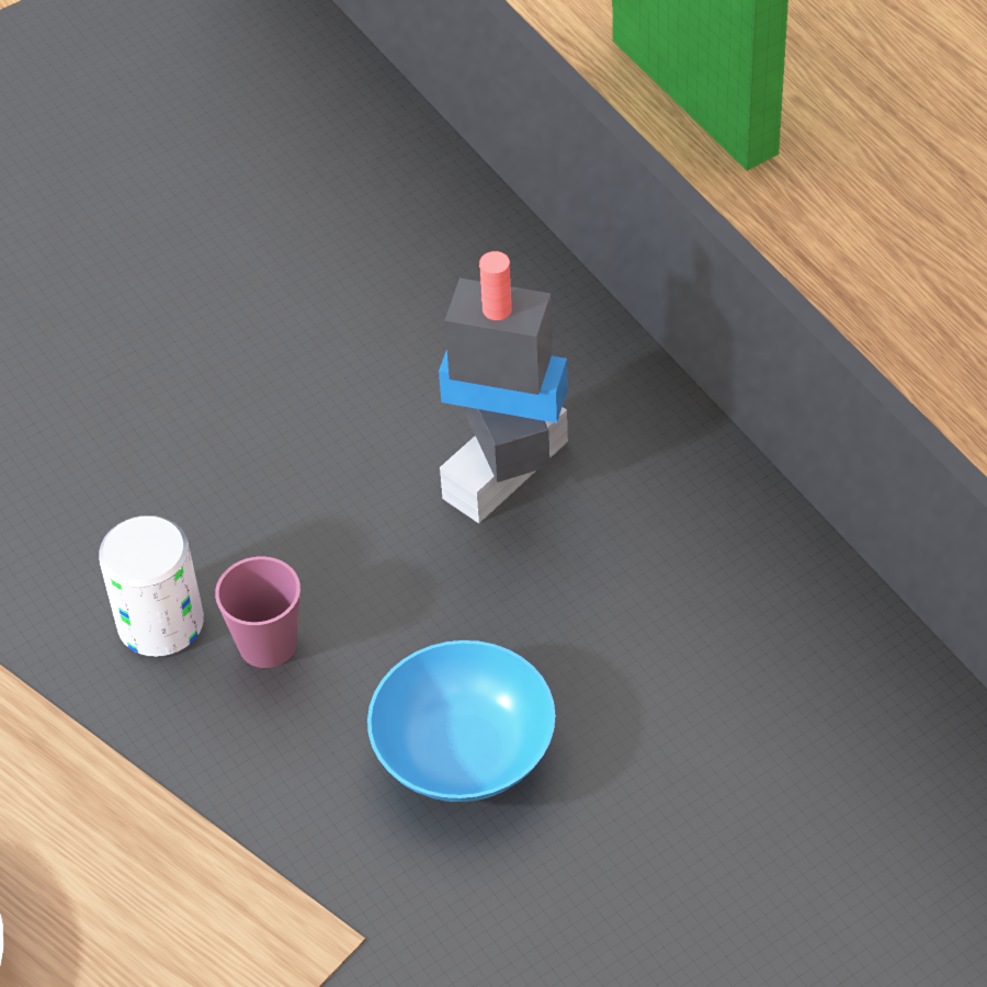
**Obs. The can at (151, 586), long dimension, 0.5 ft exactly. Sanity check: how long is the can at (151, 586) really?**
0.5 ft

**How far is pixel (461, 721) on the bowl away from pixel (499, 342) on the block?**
About 1.3 ft

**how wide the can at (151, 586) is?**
About 0.3 ft

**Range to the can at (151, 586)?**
About 8.9 ft

